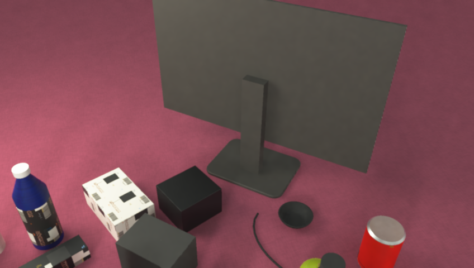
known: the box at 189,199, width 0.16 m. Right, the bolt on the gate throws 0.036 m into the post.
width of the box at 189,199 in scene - 0.16 m
